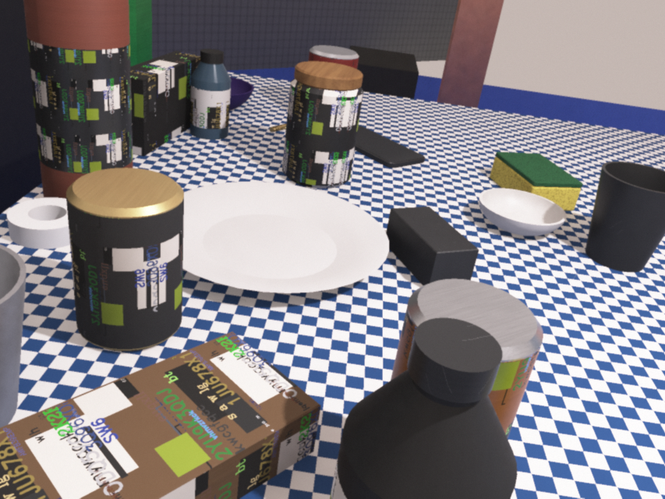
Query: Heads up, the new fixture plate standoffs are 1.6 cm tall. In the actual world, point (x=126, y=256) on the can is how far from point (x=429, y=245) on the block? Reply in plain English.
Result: Point (x=126, y=256) on the can and point (x=429, y=245) on the block are 26.6 cm apart.
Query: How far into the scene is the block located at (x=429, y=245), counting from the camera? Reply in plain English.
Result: Measured from the camera, the block located at (x=429, y=245) is 54 cm away.
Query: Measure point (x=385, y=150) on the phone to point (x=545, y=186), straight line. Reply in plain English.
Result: Measured point to point, point (x=385, y=150) on the phone and point (x=545, y=186) are 22.4 cm apart.
